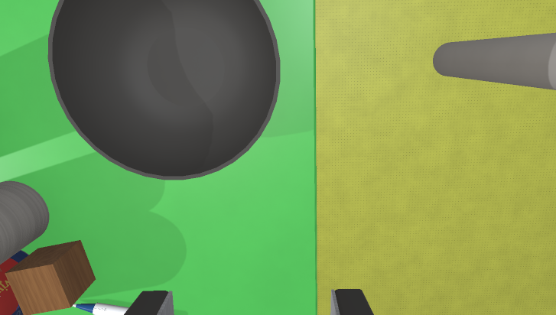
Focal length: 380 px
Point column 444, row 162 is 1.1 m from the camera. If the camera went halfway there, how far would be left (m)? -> 0.55 m
